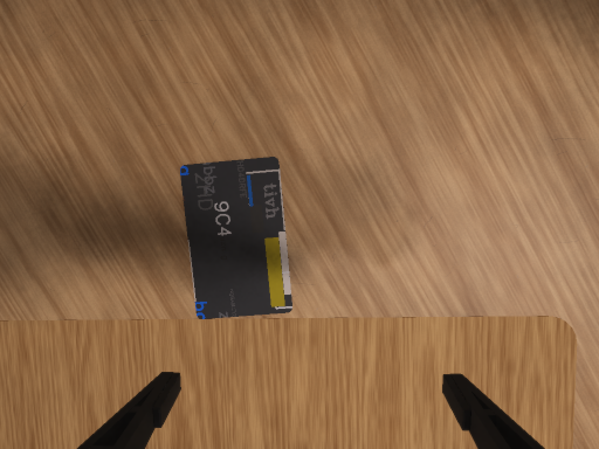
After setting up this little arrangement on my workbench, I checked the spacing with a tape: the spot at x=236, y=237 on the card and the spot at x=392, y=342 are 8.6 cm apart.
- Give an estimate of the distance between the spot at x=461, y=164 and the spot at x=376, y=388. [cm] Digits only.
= 11
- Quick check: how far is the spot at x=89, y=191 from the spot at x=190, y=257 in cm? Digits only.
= 5.5
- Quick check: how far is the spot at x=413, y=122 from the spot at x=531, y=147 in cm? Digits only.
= 5.3
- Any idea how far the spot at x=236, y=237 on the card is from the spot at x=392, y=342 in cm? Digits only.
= 8.6
